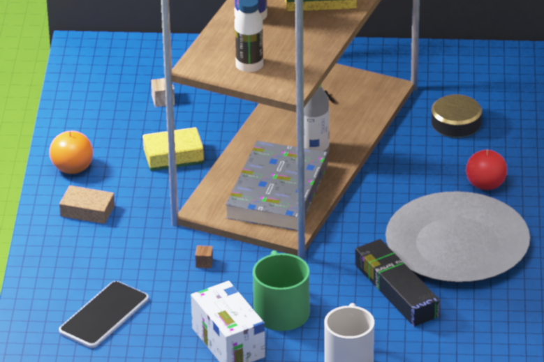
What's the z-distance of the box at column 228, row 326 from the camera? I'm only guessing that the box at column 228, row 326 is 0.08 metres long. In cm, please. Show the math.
Actual span ≈ 13.6 cm
Edges: (200, 291), (256, 360)
Span in the image = √((256 − 200)² + (360 − 291)²) = 89 px
Focal length ≈ 2840 px
Depth = focal length × actual span / span in the image = 2840 × 13.6 / 89 = 434.0 cm
